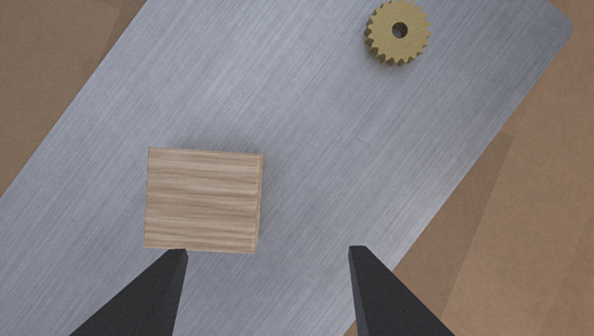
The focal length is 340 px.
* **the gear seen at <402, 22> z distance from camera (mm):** 182
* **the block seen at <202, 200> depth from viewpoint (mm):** 163
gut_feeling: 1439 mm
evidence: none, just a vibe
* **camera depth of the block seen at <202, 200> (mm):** 163
